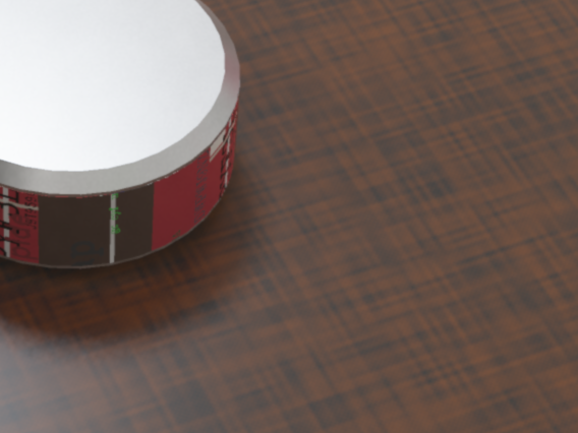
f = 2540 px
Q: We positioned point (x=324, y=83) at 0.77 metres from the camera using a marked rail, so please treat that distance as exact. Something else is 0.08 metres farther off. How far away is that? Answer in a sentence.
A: That comes to 0.85 metres.
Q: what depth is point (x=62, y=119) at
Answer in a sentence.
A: It's 0.697 metres away.
